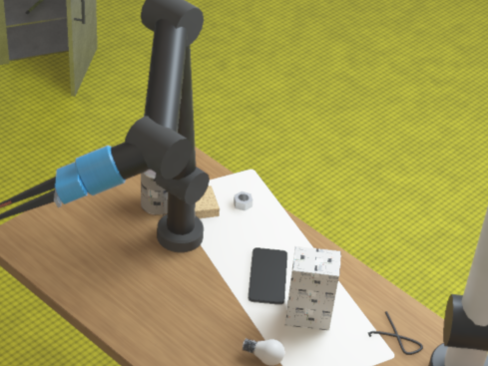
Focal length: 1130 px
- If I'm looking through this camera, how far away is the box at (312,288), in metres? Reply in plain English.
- Close to 2.17 m.
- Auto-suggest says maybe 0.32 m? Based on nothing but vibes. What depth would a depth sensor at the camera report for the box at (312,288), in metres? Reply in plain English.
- It's 2.17 m away.
